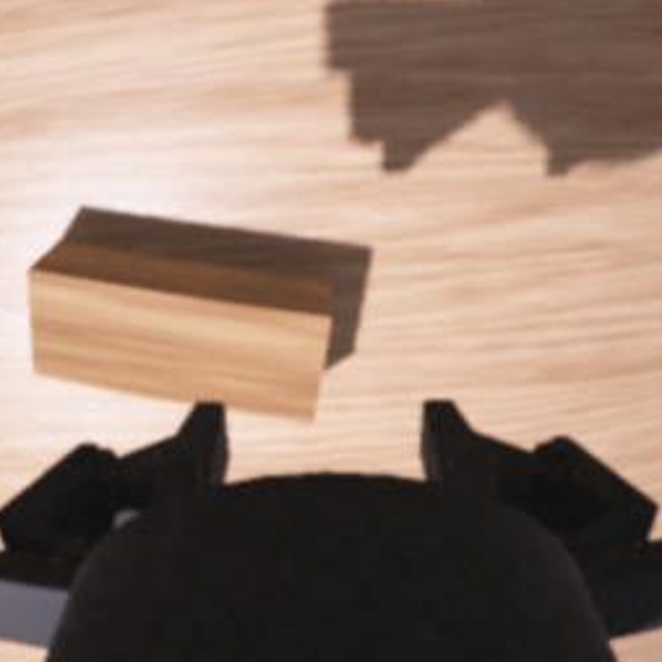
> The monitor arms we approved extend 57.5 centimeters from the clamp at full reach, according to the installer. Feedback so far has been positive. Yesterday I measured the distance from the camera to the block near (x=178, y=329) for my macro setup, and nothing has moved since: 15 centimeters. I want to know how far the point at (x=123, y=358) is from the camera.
15.4 centimeters from the camera.
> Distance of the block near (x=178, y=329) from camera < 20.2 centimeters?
yes
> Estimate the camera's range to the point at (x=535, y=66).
Depth: 14 centimeters.
